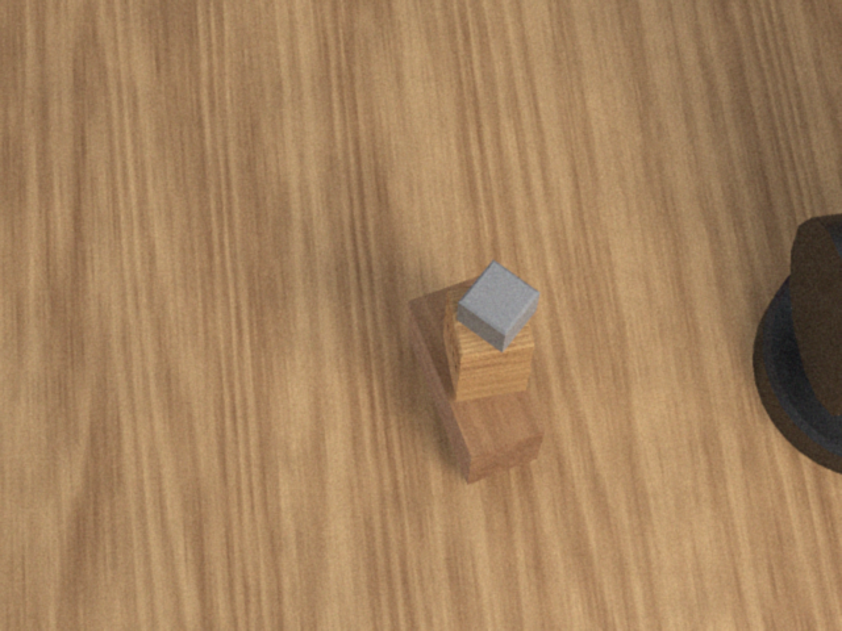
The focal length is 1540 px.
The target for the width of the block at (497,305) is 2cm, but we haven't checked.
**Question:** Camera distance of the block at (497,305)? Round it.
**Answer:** 73cm

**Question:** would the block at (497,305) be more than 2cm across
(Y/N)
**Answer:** Y

